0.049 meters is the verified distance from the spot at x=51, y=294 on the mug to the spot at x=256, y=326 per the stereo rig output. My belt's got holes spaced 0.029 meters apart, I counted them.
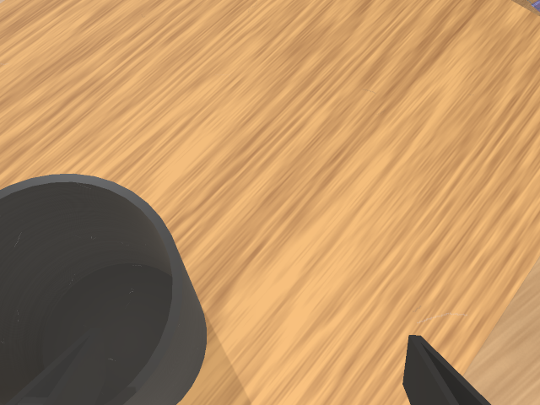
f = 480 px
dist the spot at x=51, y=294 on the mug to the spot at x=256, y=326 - 0.049 meters.
